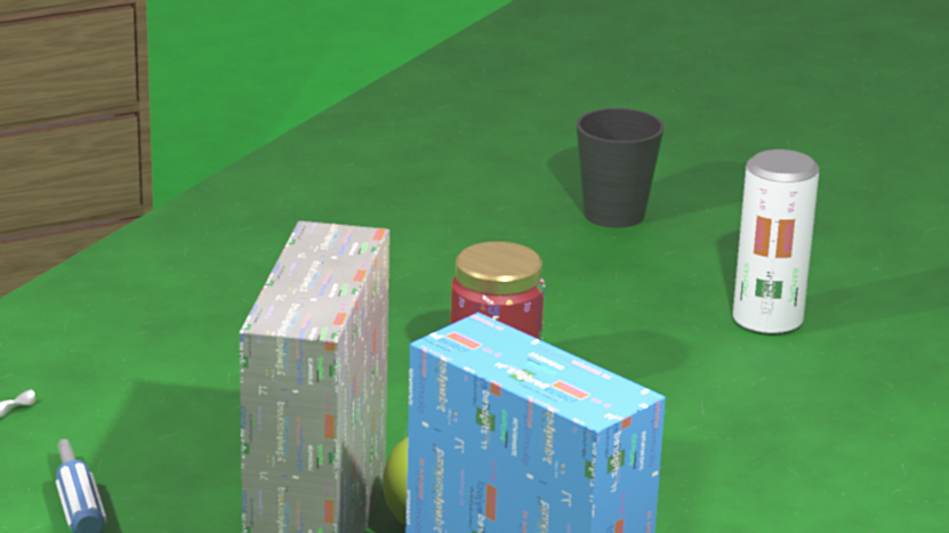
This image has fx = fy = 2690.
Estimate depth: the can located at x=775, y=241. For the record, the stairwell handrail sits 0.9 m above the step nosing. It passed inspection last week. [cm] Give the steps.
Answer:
Actual size ≈ 5.1 cm
Endpoints: (740, 239), (810, 245)
Apparent size = √((810 − 740)² + (245 − 239)²) = 70 px
Distance from the camera = focal length × actual size ÷ apparent size = 2690 × 5.1 ÷ 70 = 196.0 cm
